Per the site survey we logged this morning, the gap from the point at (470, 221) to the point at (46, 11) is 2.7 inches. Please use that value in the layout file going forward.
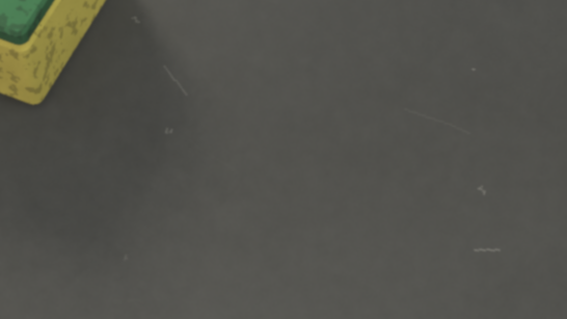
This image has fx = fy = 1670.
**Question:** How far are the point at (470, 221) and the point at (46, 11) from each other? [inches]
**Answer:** 2.7 inches

